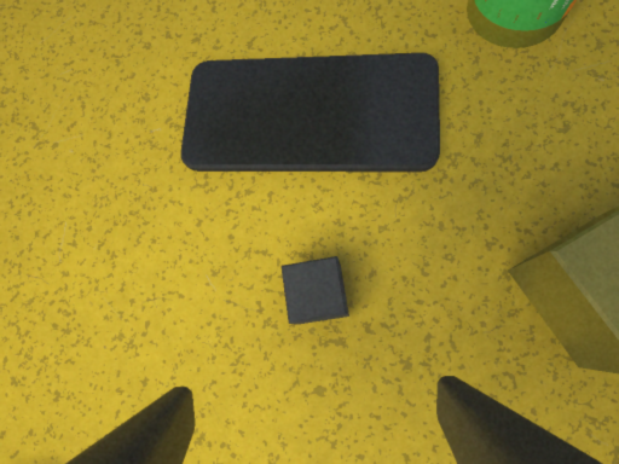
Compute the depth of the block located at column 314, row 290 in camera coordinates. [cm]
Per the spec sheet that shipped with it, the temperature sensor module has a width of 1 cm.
20.2
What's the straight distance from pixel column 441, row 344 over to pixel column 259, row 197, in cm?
13
